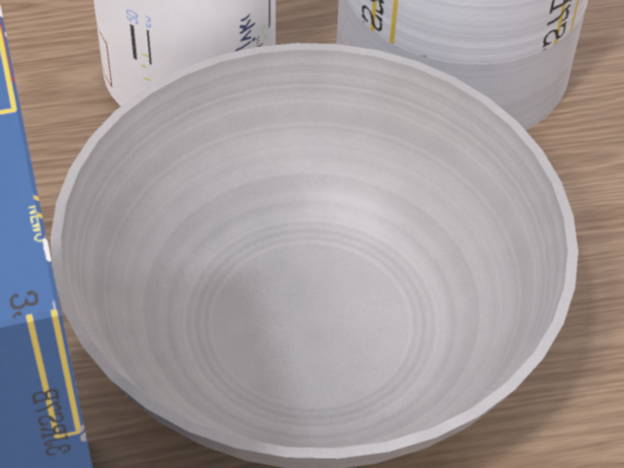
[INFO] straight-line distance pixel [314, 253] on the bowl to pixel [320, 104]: 0.049 meters.
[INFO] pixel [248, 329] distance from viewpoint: 0.441 meters.
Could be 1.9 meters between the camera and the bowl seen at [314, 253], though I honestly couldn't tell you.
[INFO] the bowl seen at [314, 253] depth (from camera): 0.461 meters.
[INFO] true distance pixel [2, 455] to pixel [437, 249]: 0.218 meters.
